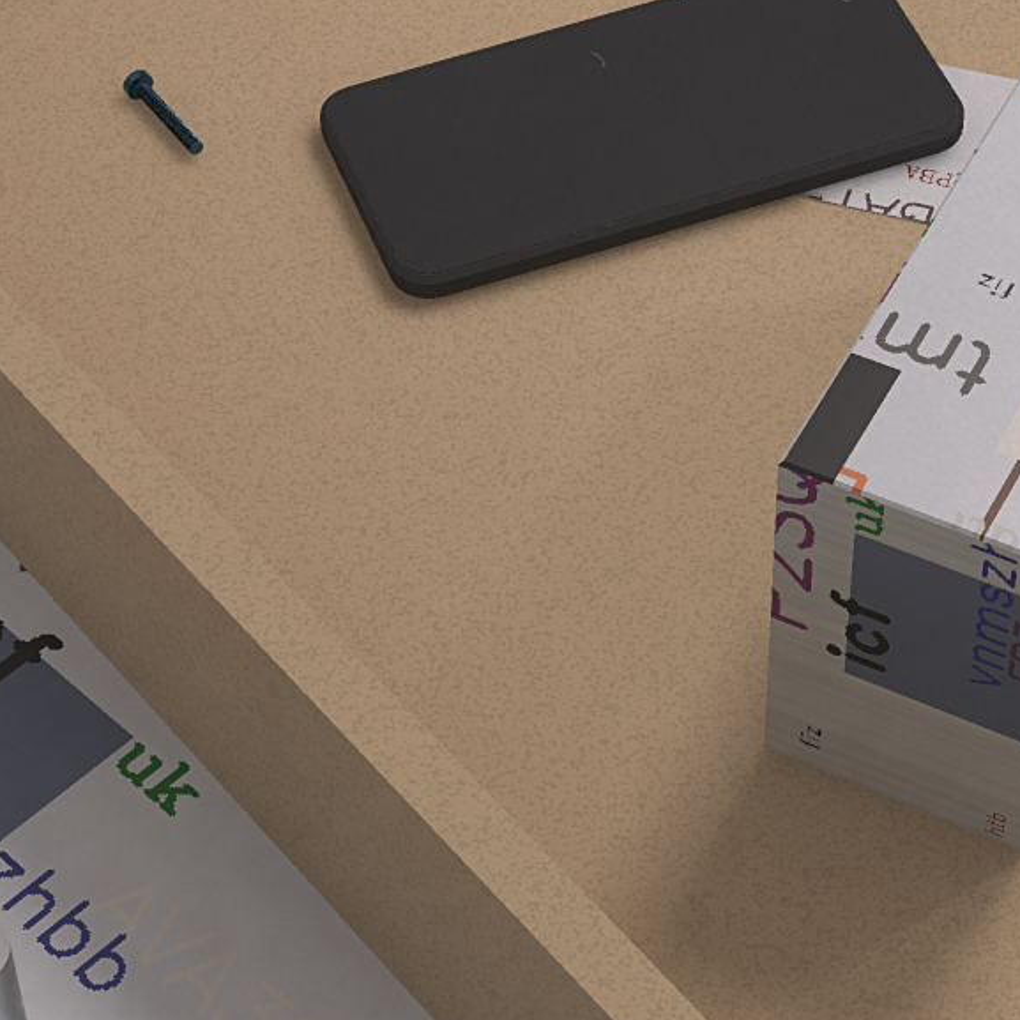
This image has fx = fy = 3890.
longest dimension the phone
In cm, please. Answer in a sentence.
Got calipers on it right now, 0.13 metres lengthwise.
It's 13 centimetres.
